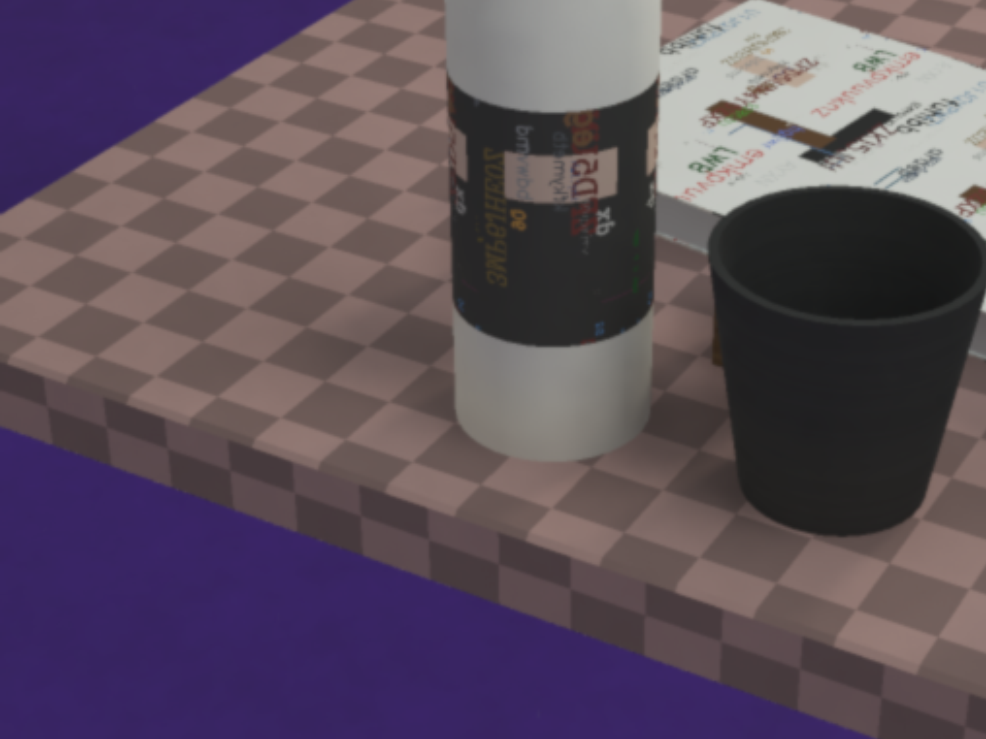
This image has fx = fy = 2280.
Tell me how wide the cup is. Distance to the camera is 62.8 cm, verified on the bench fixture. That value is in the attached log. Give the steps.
Depth ≈ 62.8 cm (from the question)
Edge pixels: (716, 322), (956, 393)
Size in the image = √((956 − 716)² + (393 − 322)²) = 250 px
Physical size = depth × size in the image / focal length = 62.8 × 250 / 2280 = 6.9 cm
